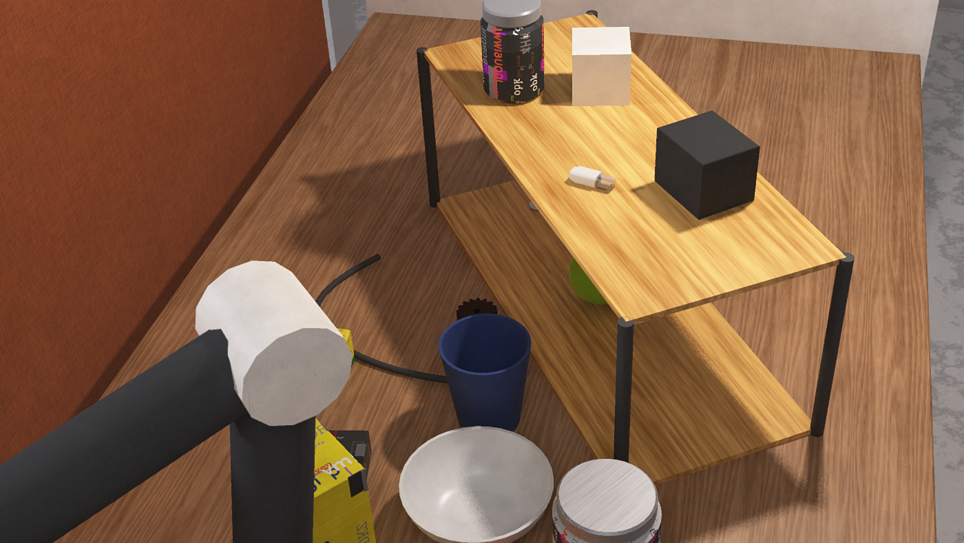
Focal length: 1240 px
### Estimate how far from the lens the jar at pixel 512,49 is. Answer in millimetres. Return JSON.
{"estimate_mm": 1206}

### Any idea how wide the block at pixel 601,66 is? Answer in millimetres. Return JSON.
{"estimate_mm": 56}

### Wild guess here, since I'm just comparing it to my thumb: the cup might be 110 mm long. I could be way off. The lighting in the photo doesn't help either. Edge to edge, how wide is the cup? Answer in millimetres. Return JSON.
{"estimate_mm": 74}

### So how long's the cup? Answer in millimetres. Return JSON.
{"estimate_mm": 106}

